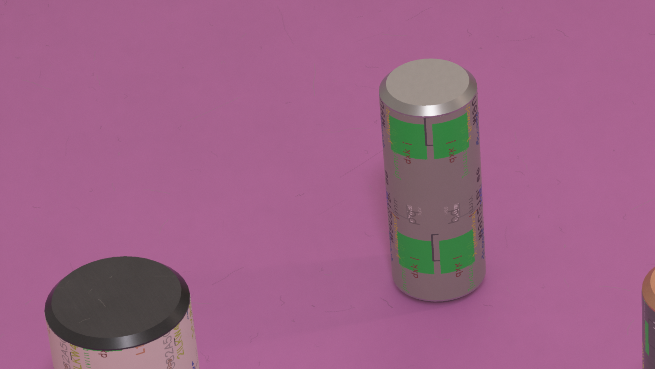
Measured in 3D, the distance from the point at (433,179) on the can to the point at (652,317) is 20 cm.
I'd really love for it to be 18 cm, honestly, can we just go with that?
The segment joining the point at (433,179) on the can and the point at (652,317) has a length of 20 cm.
